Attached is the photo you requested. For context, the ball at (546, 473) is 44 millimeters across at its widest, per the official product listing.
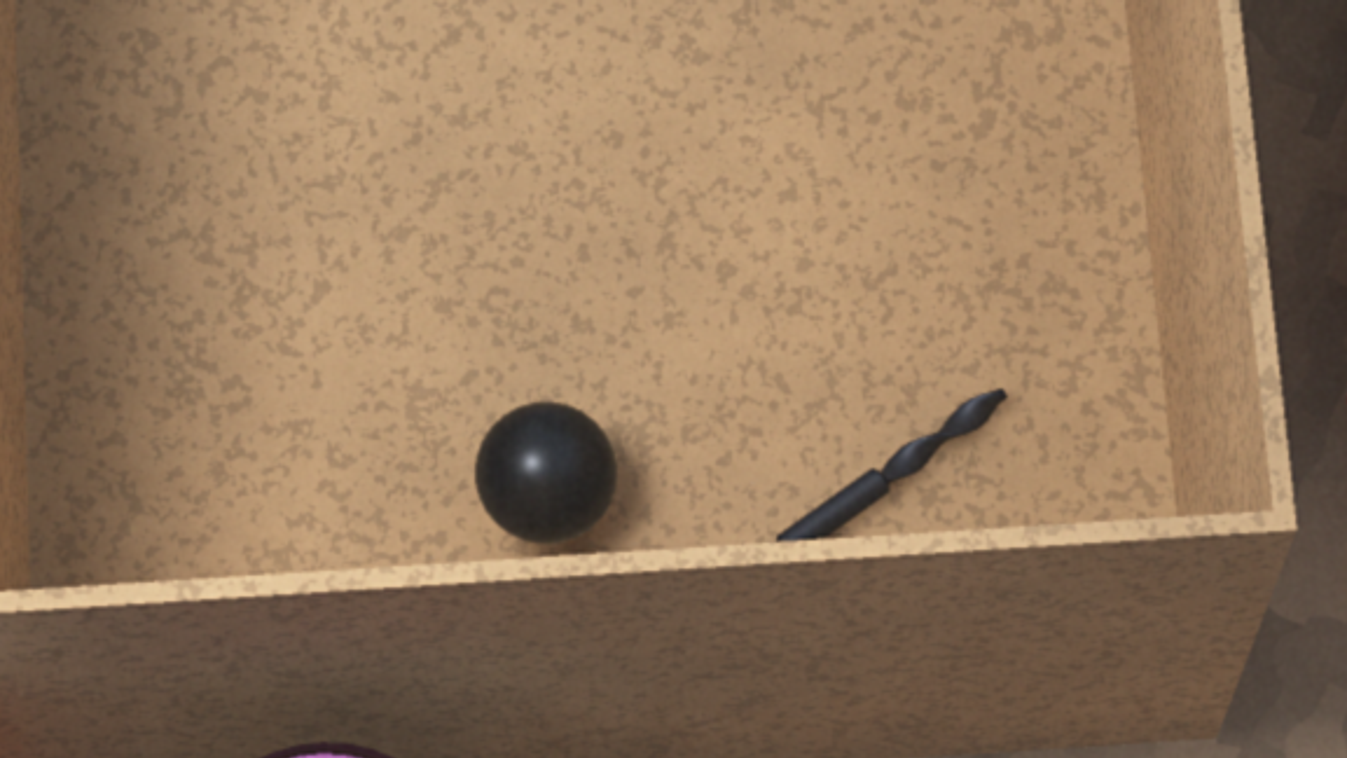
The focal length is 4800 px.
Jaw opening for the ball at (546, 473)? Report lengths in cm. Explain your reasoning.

Real span = 4.4 cm (given)
Answer: 4.4 cm
